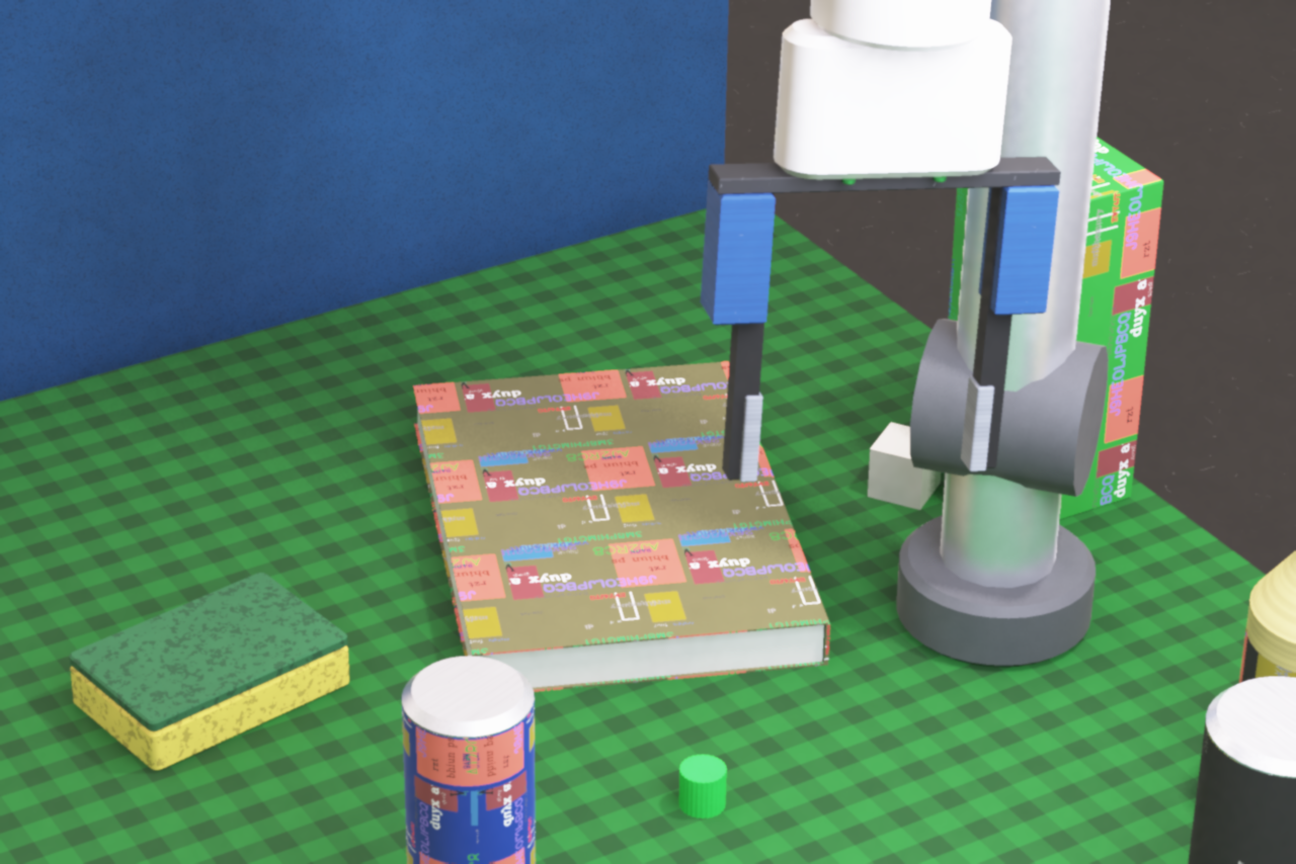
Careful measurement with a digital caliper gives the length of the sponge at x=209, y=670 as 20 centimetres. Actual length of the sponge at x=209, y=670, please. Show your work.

Real span ≈ 20.0 cm, as given
So the length is 20.0 cm.
